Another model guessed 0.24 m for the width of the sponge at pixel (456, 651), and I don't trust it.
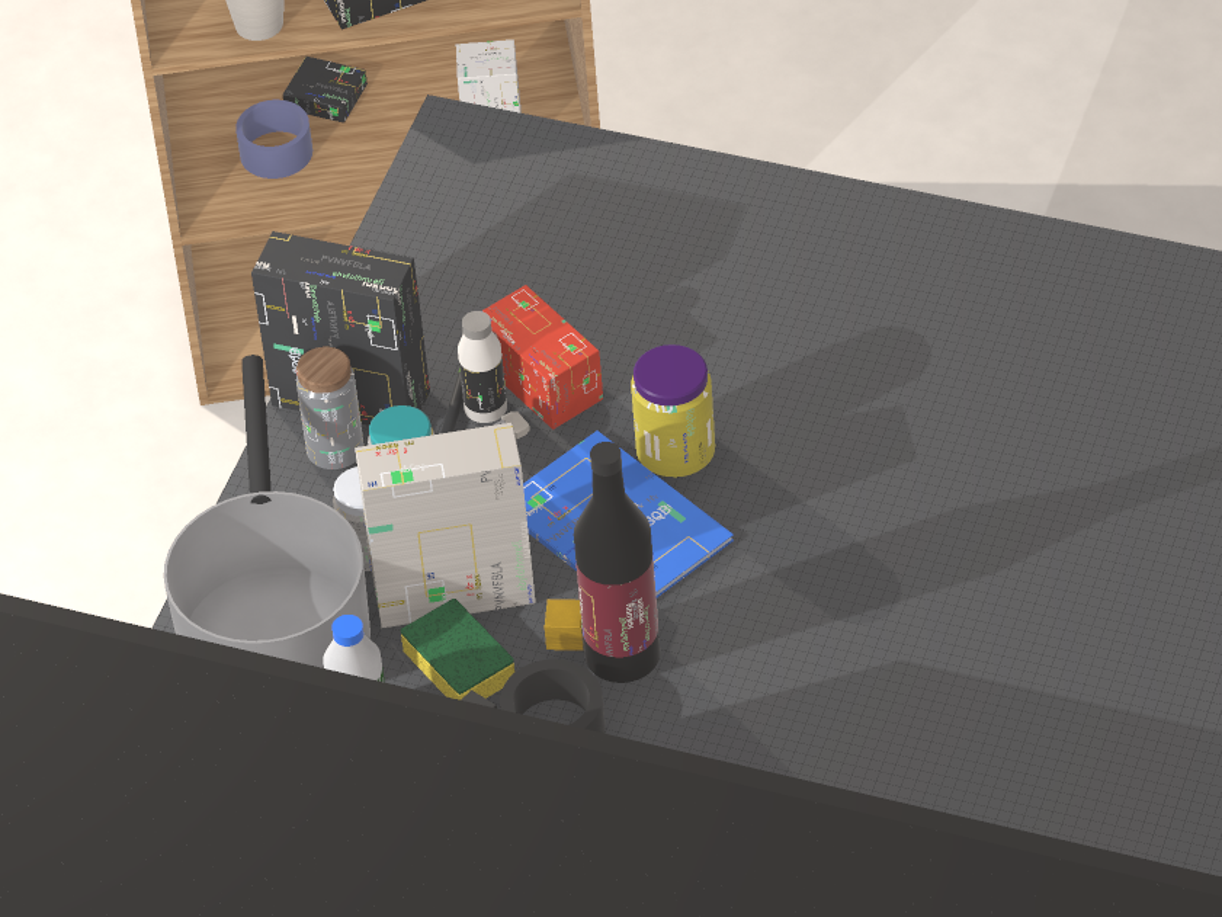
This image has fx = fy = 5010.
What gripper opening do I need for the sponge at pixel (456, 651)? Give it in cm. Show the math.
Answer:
Distance: about 502.0 cm
Edges: (430, 678), (483, 628)
Apparent span = sqrt((483 - 430)^2 + (678 - 628)^2) = 73 px
Actual span = distance * apparent span / focal length = 502.0 * 73 / 5010 = 7.3 cm
